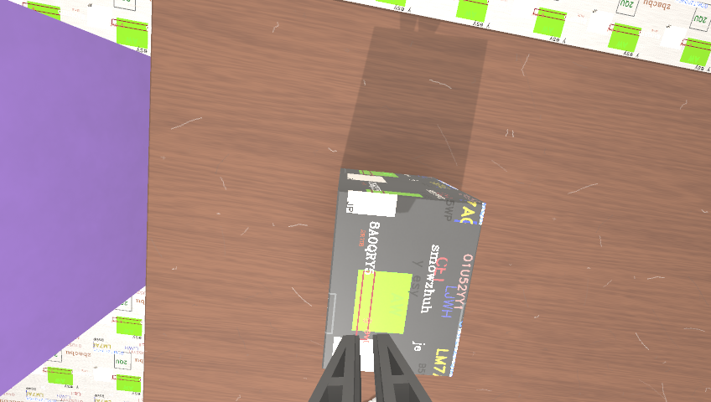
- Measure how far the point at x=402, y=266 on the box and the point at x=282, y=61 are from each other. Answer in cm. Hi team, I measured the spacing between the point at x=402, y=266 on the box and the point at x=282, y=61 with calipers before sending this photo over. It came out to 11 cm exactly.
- 11 centimetres
